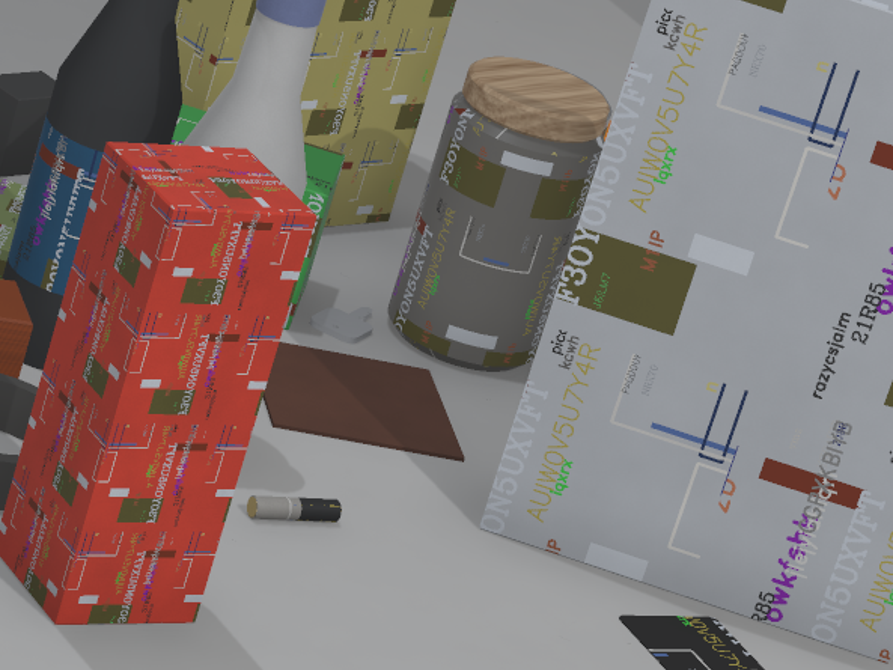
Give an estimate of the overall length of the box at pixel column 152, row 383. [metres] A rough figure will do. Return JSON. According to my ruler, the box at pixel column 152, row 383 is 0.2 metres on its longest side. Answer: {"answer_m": 0.2}
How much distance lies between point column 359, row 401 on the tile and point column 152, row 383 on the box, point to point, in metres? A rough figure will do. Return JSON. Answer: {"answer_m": 0.3}
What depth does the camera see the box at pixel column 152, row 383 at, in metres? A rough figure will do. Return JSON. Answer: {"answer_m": 1.7}
